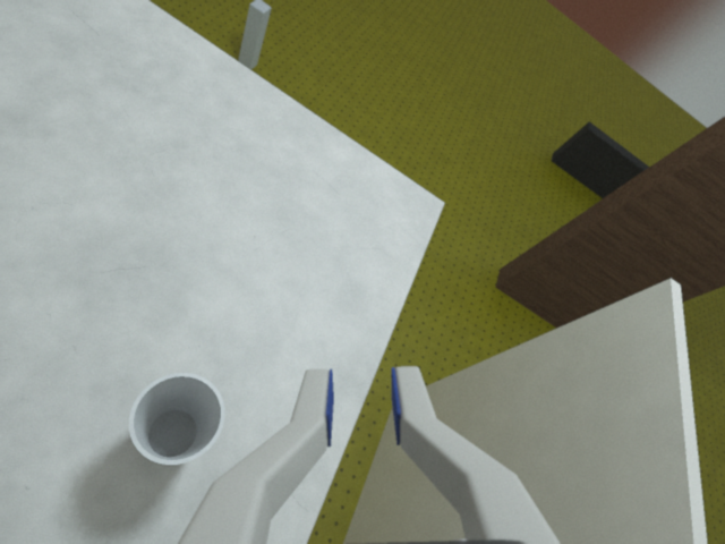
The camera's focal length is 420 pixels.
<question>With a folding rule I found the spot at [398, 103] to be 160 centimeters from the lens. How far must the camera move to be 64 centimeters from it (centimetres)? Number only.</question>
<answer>96</answer>
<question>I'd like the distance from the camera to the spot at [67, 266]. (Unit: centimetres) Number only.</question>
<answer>31.5</answer>
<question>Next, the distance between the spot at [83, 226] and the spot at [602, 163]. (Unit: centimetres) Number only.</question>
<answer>196.4</answer>
